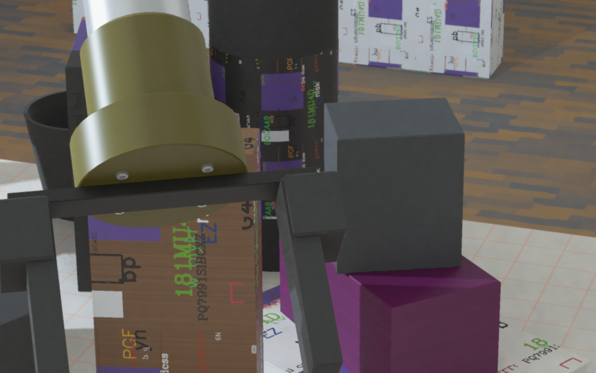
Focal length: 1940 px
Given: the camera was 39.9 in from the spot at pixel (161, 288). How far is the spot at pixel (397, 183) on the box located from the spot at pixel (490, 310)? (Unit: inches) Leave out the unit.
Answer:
3.4
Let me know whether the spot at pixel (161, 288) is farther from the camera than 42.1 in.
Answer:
No.
